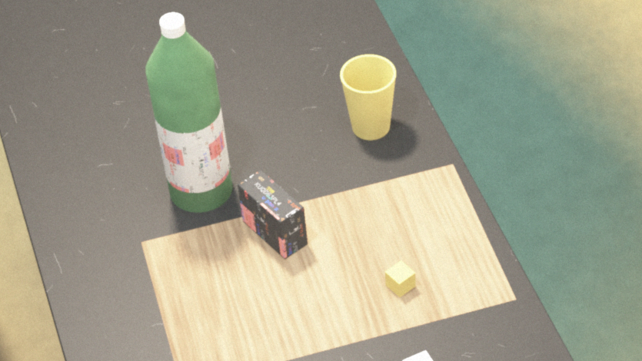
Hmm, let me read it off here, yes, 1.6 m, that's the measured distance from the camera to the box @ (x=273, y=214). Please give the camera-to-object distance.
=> 1.6 m
